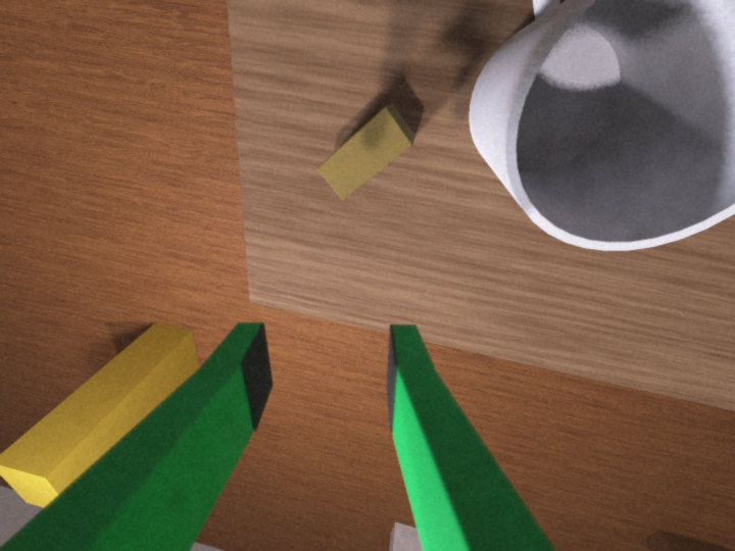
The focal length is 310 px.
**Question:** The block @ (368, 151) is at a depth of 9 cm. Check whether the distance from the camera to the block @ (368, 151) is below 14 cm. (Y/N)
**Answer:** Y.

